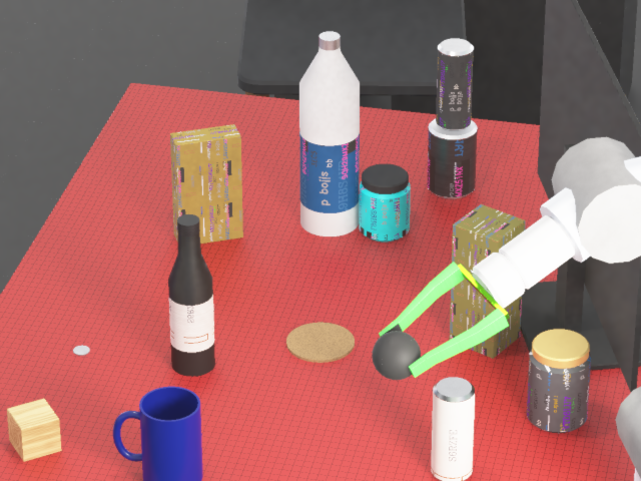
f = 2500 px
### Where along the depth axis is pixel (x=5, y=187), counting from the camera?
5.3 m

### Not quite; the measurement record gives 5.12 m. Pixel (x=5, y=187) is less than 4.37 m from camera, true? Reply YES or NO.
NO

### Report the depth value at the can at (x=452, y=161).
3.65 m

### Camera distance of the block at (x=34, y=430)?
3.12 m

